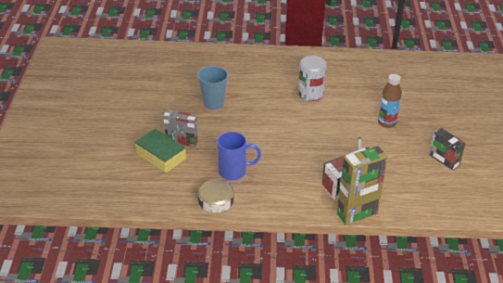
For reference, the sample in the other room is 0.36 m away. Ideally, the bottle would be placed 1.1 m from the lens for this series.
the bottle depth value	1.95 m
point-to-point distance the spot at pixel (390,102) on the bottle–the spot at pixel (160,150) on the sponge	0.61 m
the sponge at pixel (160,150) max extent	0.12 m
